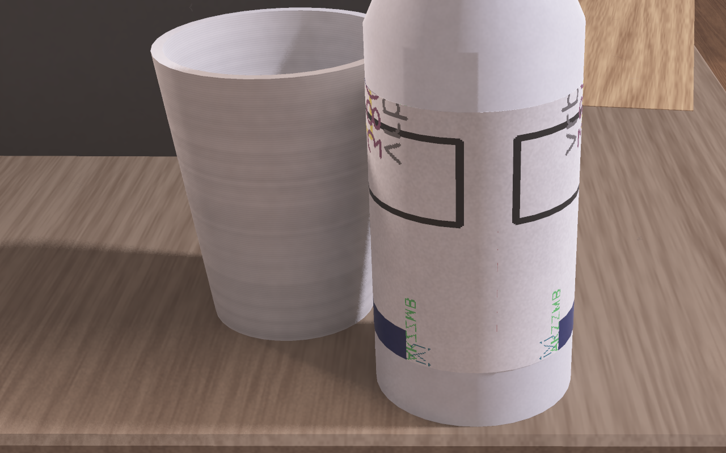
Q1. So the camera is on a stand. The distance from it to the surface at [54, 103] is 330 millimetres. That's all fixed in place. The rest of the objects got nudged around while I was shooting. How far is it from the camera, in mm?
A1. 330 millimeters

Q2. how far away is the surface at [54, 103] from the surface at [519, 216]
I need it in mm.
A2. about 179 millimeters

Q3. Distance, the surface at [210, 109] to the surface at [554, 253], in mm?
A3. about 66 millimeters

